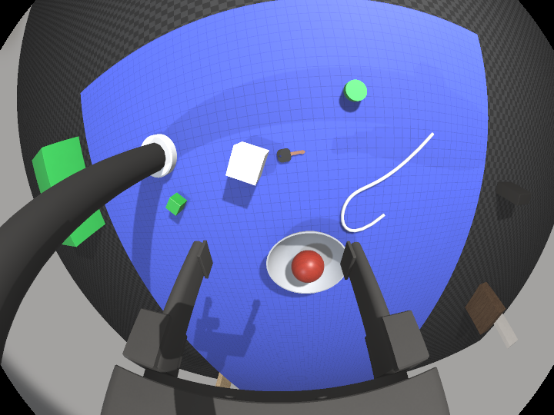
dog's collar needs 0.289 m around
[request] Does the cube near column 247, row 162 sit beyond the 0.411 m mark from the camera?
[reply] No
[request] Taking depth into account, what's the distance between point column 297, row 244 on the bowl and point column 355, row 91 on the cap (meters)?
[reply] The distance from point column 297, row 244 on the bowl to point column 355, row 91 on the cap is 0.314 m.
